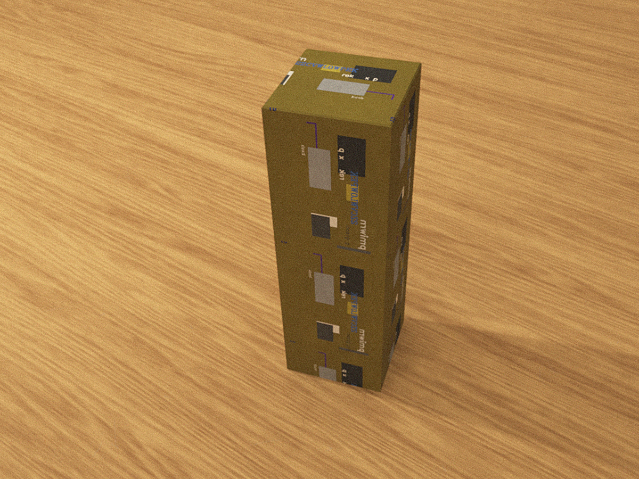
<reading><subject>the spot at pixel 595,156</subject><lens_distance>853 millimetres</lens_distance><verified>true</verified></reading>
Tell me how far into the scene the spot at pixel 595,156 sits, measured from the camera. The depth is 853 millimetres.
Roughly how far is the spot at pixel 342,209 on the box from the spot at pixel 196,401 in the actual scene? I get 233 millimetres.
